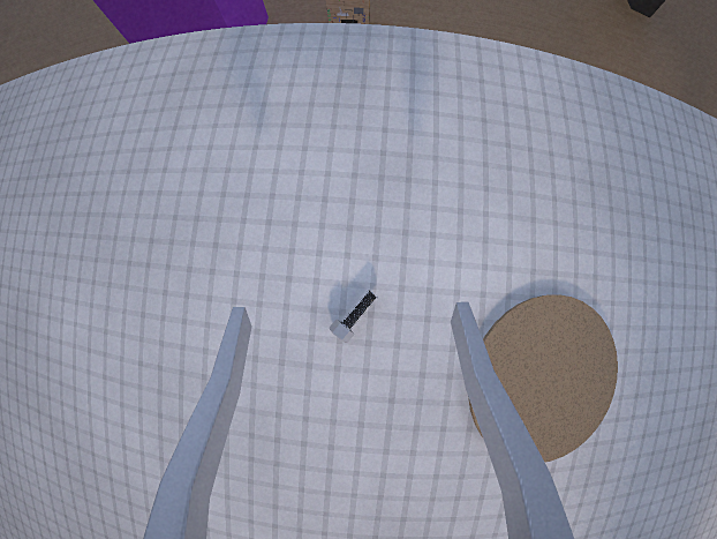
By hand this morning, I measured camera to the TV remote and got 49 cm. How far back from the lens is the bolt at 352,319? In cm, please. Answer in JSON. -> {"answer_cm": 16.2}
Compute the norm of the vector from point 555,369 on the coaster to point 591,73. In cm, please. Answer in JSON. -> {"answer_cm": 18.8}
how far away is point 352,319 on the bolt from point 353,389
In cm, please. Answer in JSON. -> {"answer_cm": 3.4}
